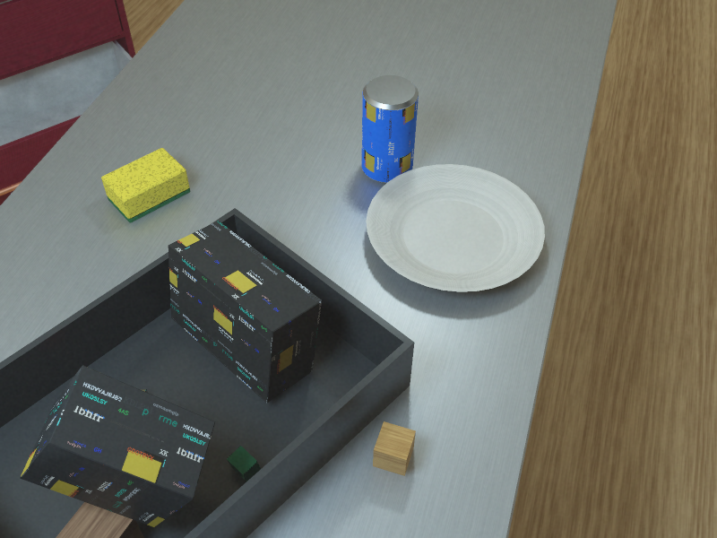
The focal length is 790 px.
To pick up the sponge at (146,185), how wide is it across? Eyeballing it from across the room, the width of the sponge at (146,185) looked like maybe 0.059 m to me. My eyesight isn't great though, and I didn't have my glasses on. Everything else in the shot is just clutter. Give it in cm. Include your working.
Depth: about 95.7 cm
Opposite edges: (135, 160), (158, 207)
Apparent size = sqrt((158 - 135)^2 + (207 - 160)^2) = 52 px
True size = depth * apparent size / focal length = 95.7 * 52 / 790 = 6.3 cm
